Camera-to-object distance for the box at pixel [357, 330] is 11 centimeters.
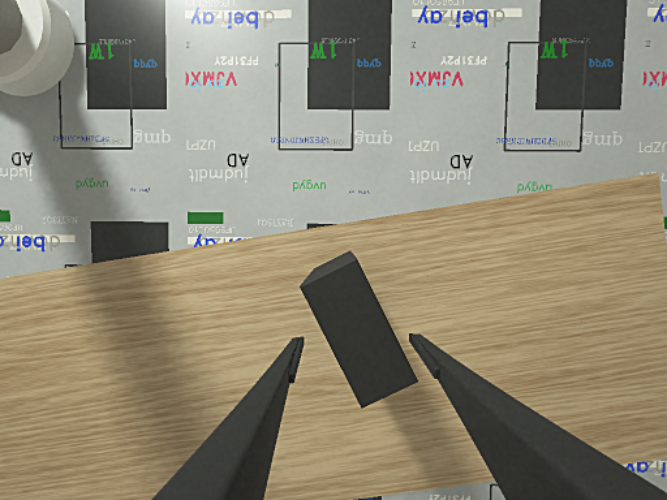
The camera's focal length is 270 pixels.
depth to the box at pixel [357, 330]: 11 centimeters
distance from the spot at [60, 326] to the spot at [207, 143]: 15.7 centimeters
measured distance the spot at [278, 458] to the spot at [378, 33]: 28.3 centimeters
